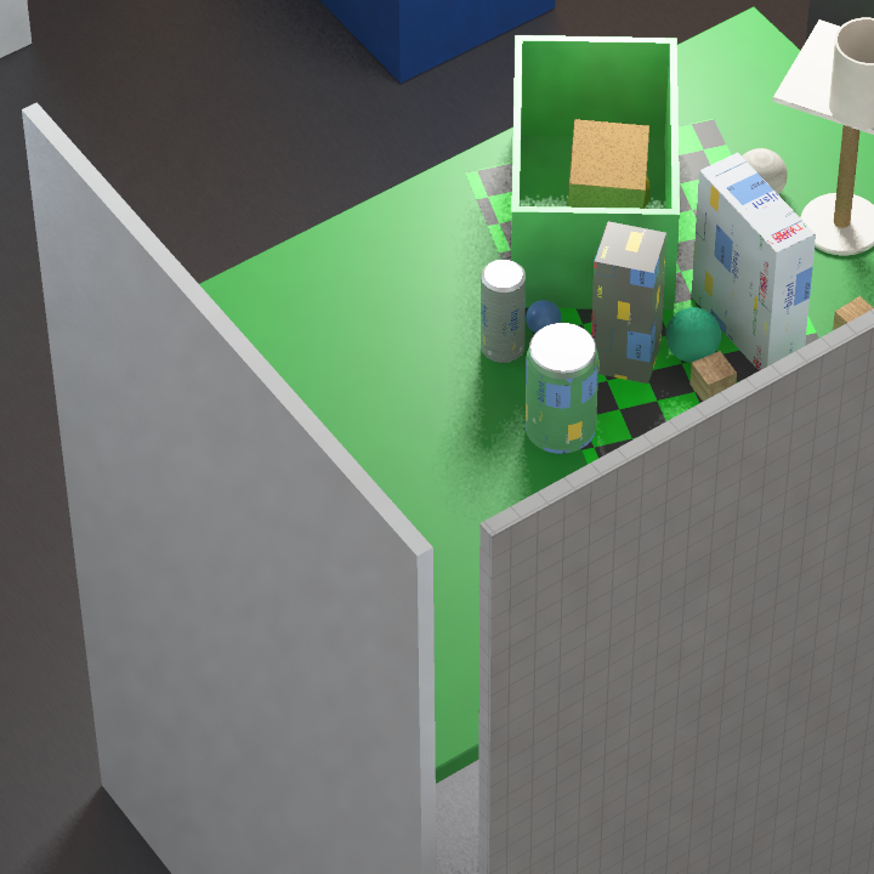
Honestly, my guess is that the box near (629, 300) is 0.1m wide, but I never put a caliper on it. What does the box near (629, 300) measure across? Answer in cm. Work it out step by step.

Distance ~ 477.9 cm
Edges: (593, 300), (662, 304)
Apparent span = sqrt((662 - 593)**2 + (304 - 300)**2) = 69 px
Focal length ~ 4050 px
Real span = distance * apparent span / focal length = 477.9 * 69 / 4050 = 8.1 cm
